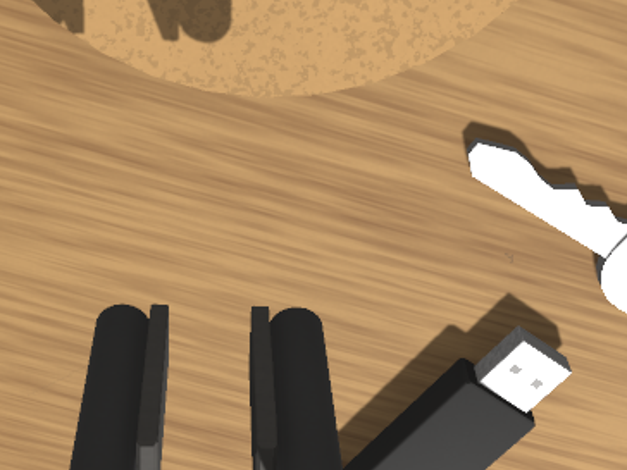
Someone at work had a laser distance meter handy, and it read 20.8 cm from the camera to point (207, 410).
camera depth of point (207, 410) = 20.8 cm.
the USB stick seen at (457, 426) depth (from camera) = 20.2 cm.
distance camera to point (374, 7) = 16.2 cm.
